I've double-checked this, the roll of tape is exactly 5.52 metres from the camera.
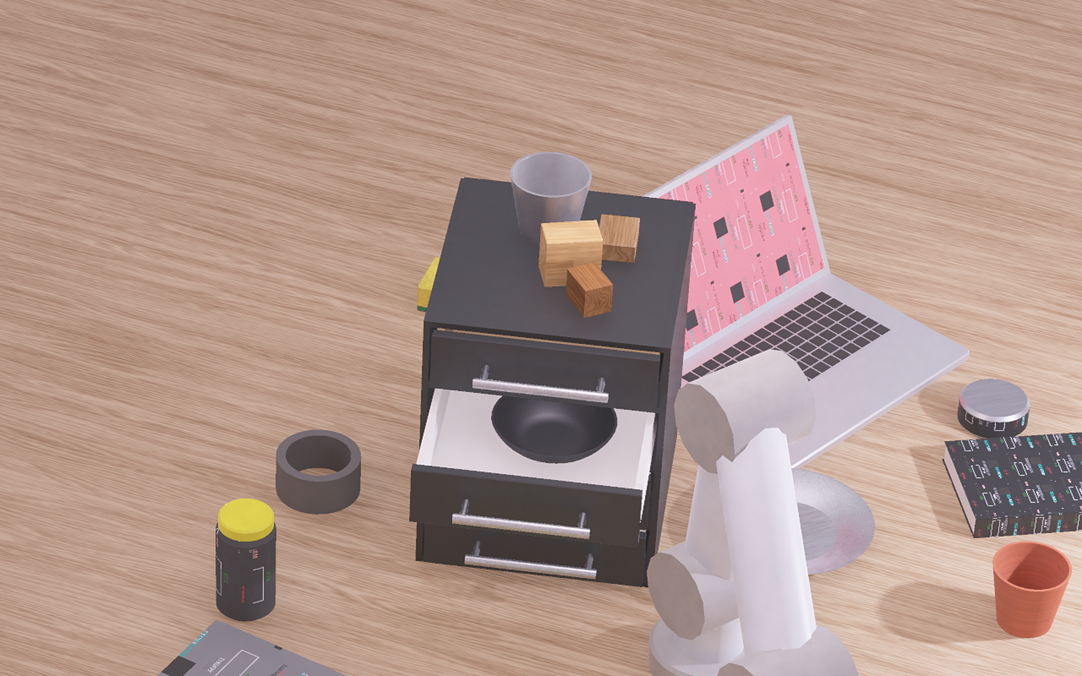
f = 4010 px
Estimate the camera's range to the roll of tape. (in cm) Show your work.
Depth = 552.0 cm (as stated)
Answer: 552.0 cm
